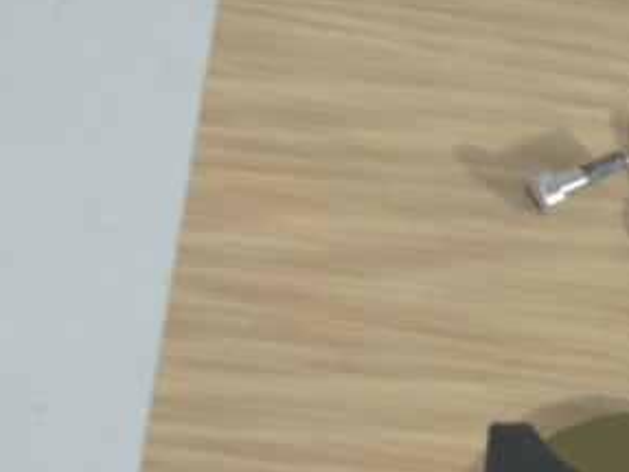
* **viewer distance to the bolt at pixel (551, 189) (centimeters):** 22
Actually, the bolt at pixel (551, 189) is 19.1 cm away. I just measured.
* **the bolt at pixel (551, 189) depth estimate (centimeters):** 19.1
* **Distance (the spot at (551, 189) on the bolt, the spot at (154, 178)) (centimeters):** 9.4
